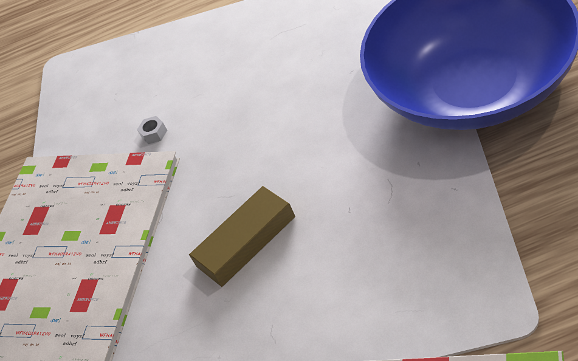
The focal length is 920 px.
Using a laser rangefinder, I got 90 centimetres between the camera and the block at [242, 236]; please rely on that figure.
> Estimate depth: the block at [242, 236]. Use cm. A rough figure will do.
90
